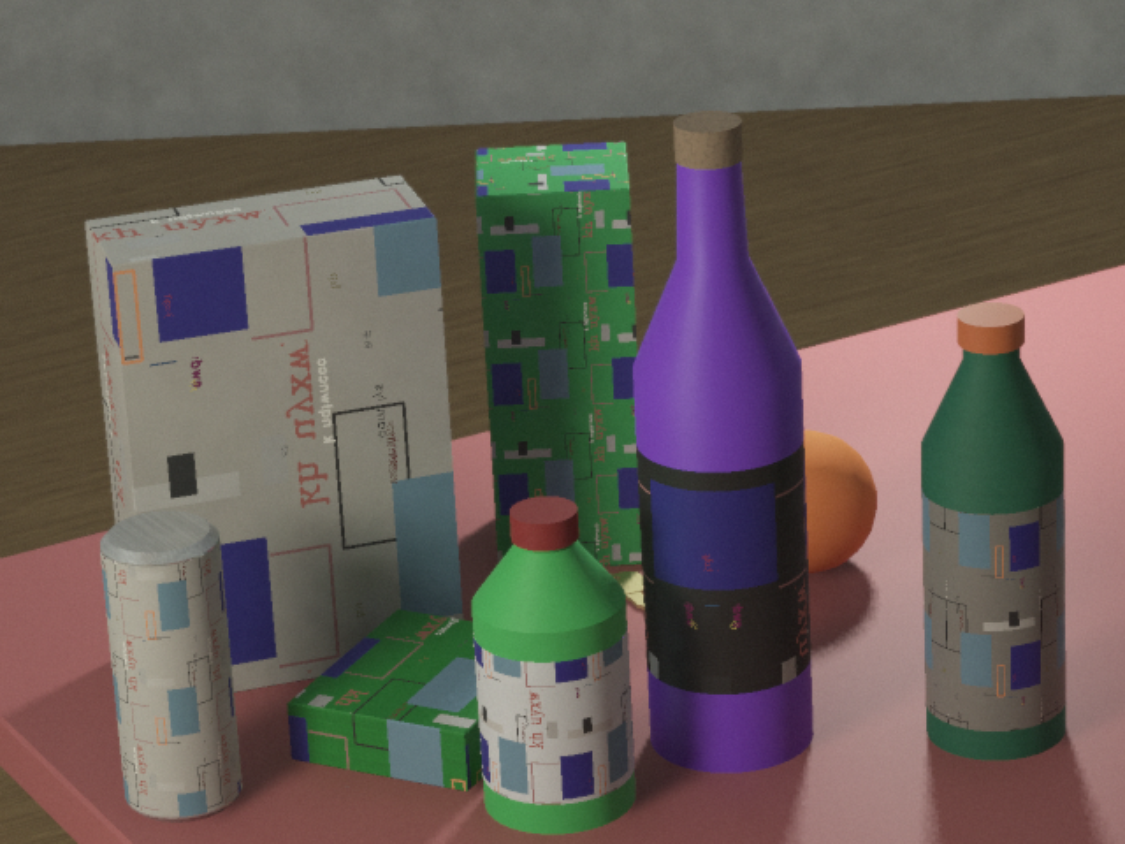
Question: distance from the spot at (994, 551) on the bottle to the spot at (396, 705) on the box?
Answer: It comes to 0.28 m.

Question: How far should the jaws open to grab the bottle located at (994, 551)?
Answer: Looks like 0.06 m.

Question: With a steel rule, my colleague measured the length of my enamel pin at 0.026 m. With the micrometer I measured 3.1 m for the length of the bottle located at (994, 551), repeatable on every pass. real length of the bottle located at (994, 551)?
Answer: That 3.1 m doesn't fit this picture. I'd estimate 0.21 m.

